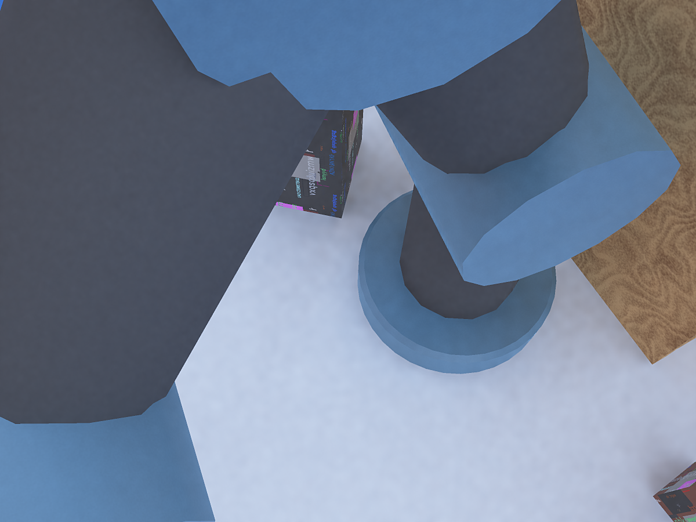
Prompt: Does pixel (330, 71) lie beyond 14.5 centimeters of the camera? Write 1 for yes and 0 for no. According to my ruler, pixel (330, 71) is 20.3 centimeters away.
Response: 1

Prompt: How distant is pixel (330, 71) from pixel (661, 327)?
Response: 50.2 centimeters

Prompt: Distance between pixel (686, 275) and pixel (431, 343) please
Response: Straight line: 21.5 centimeters.

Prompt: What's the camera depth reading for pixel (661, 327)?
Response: Depth: 59.9 centimeters.

